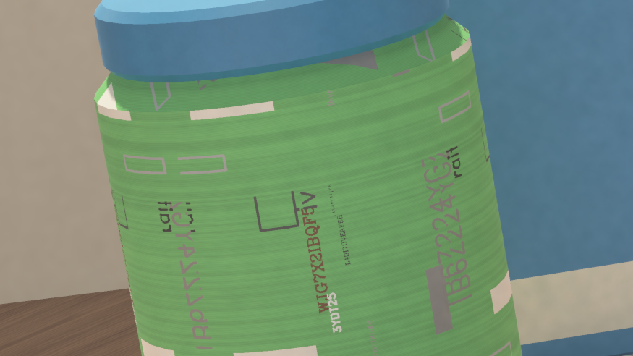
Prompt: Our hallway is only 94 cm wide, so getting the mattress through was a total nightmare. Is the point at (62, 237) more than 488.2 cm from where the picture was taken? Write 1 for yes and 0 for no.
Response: 0

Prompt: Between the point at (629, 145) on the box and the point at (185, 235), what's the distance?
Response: 14 cm.

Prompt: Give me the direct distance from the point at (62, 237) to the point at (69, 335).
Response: 20.2 cm.

